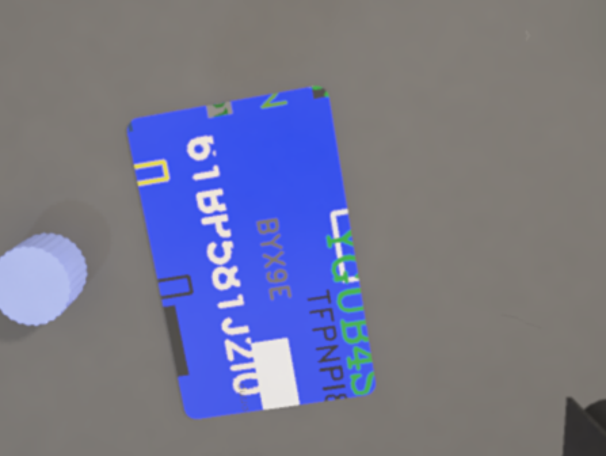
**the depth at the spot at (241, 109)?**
19.3 centimeters.

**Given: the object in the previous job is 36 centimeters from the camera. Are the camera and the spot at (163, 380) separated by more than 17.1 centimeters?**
Yep.

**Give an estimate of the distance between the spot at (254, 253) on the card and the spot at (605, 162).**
9.4 centimeters.

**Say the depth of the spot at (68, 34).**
18.9 centimeters.

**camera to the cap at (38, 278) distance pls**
18.8 centimeters.

